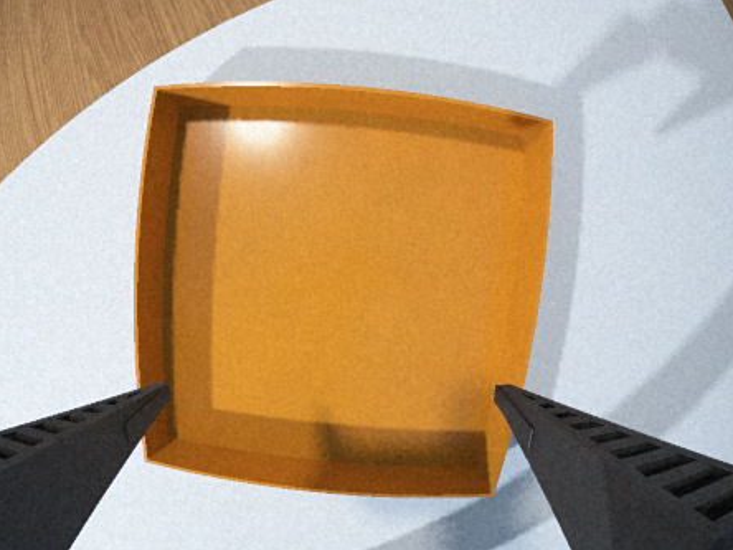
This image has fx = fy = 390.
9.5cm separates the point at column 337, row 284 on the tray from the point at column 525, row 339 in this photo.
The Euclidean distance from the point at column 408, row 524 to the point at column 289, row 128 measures 24cm.
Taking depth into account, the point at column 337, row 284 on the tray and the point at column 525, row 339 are 9.5cm apart.
